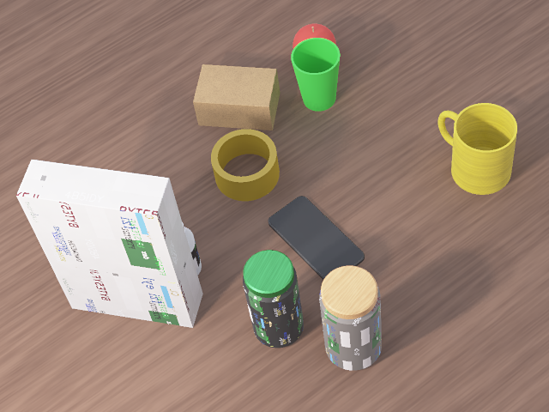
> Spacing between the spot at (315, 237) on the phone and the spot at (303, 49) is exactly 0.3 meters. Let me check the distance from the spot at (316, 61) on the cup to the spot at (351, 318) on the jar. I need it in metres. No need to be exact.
0.5
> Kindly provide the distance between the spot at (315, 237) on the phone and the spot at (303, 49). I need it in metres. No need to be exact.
0.3
